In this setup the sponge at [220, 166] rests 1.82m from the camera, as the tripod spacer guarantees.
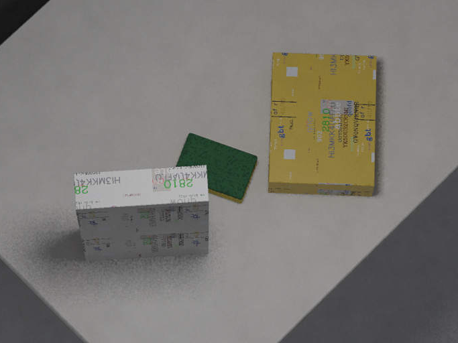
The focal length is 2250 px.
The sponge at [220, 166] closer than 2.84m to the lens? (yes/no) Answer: Yes.
